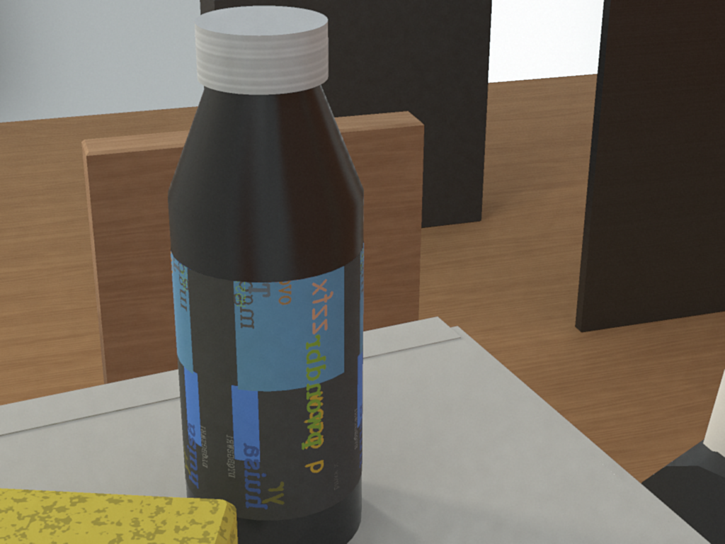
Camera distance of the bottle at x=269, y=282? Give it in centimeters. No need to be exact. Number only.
27
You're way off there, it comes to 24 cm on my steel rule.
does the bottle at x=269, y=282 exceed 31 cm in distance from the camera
no
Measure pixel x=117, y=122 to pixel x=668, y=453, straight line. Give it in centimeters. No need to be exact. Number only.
247
